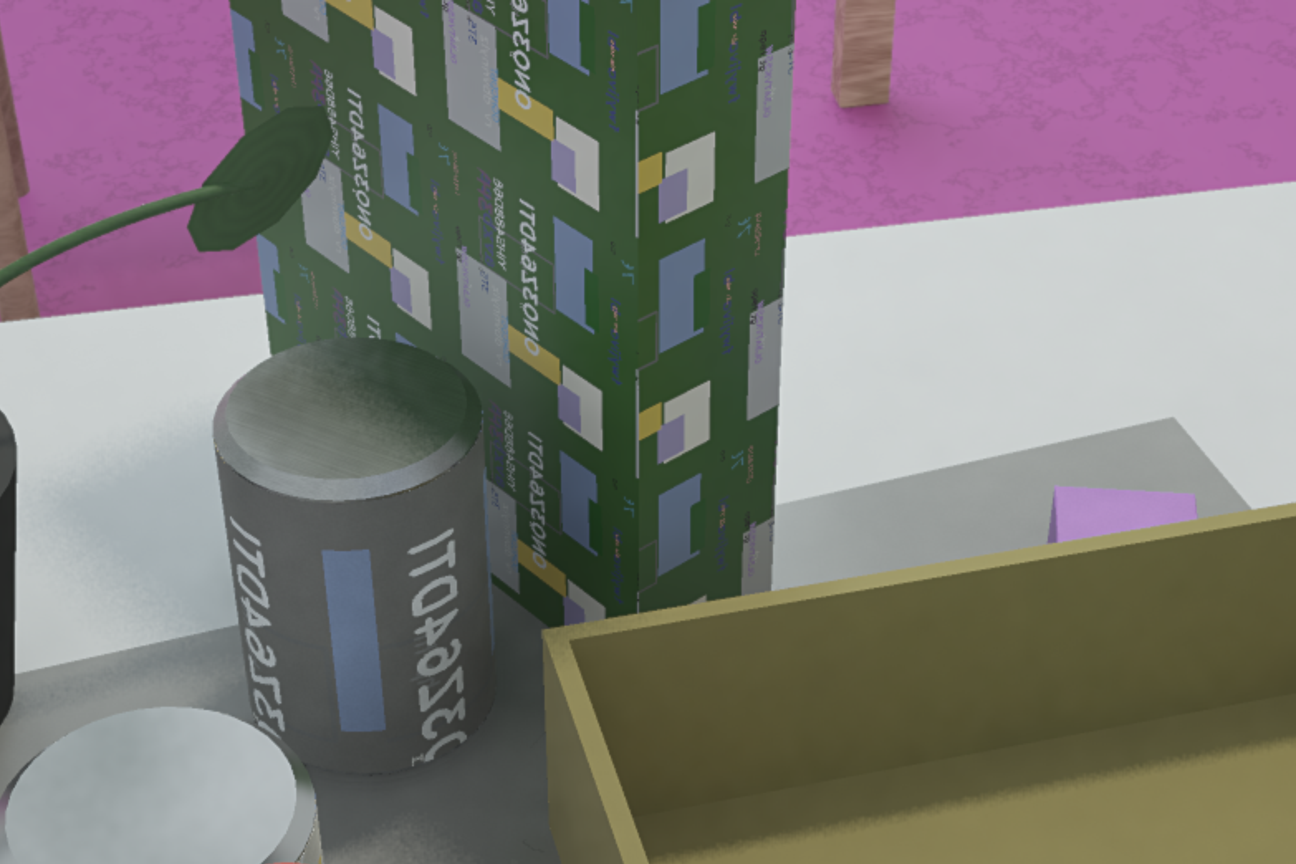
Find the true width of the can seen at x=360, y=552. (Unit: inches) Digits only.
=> 2.8
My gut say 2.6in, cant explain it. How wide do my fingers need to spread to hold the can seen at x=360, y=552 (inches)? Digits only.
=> 2.8
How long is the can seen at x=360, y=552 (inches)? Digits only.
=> 5
